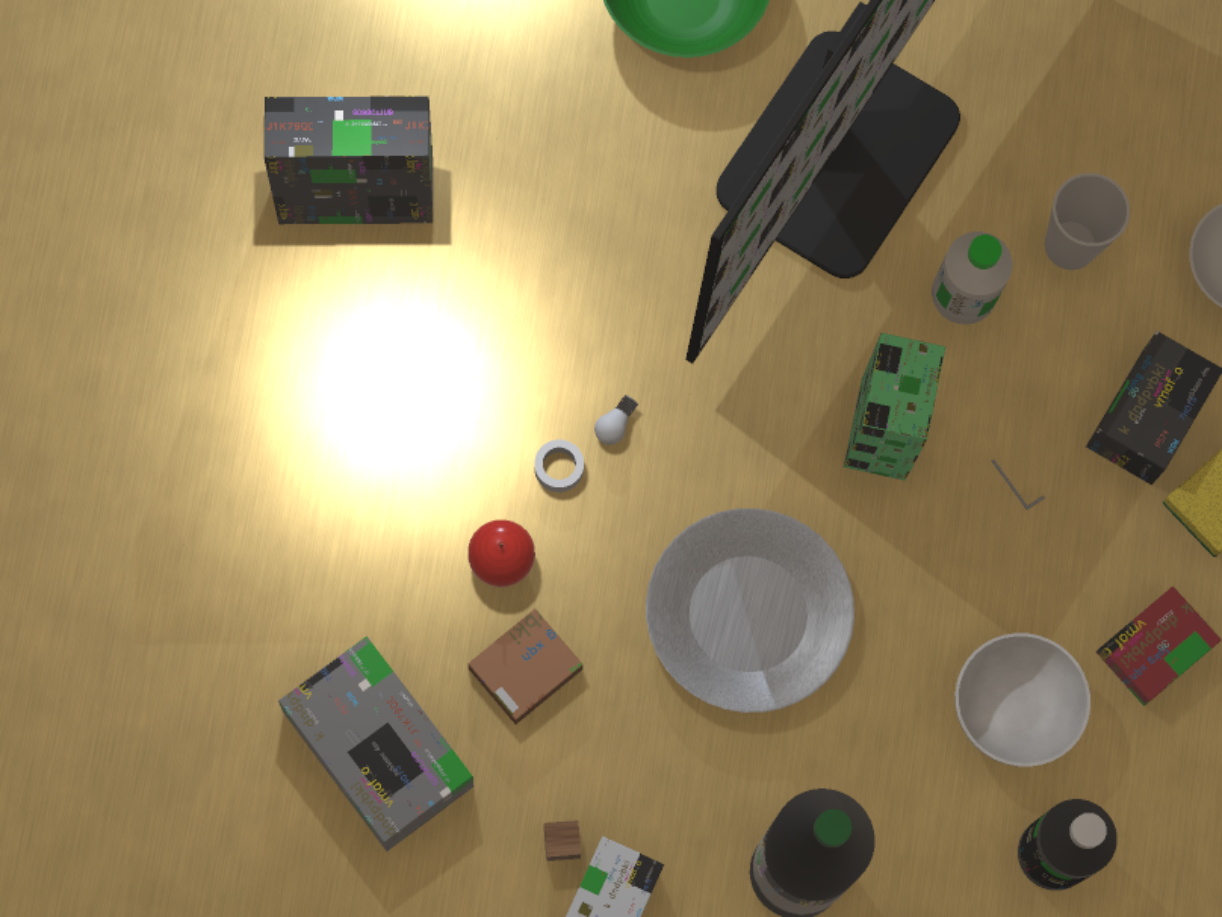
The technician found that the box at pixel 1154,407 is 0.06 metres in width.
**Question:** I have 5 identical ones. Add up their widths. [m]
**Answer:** 0.3 metres

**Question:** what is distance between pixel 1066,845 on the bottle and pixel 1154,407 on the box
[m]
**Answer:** approximately 0.36 metres

